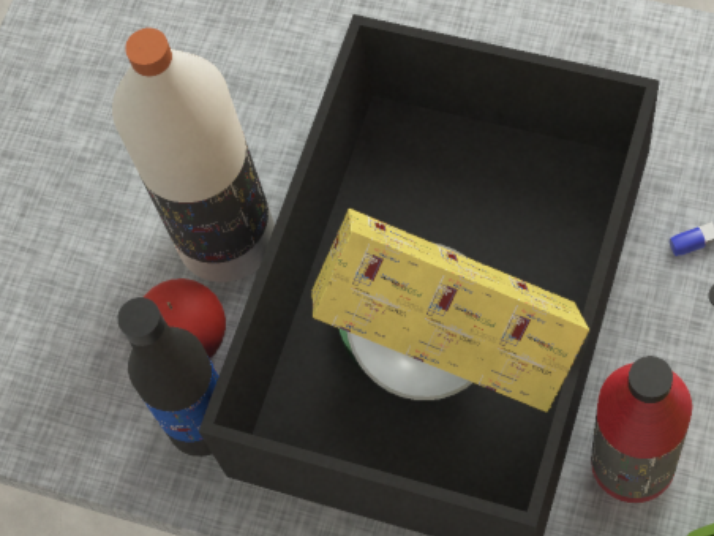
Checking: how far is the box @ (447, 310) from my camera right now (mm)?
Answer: 1128 mm
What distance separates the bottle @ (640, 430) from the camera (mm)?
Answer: 1088 mm
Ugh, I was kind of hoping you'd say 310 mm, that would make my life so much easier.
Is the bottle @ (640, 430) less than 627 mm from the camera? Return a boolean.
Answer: false
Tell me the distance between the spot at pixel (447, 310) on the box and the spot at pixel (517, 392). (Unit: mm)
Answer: 84 mm
